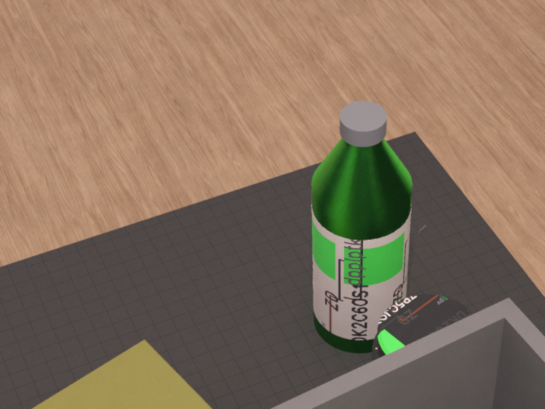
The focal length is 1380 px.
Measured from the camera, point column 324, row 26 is 275.8 centimetres away.
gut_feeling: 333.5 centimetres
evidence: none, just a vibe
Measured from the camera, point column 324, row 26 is 275.8 centimetres away.
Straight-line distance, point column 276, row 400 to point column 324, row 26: 186.1 centimetres.
